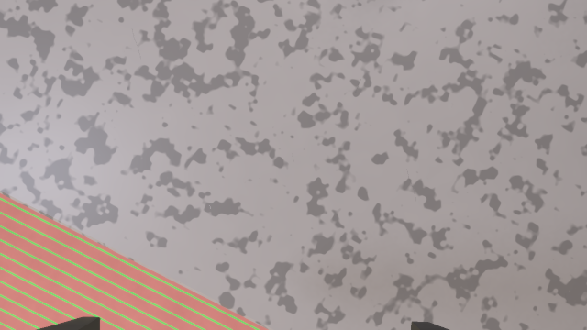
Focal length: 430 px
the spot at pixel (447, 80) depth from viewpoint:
229 millimetres
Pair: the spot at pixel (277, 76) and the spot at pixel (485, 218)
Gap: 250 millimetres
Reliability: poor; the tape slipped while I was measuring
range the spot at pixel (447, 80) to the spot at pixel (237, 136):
115 millimetres
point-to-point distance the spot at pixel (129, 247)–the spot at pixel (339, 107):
133 millimetres
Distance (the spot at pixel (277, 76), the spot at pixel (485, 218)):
133 millimetres
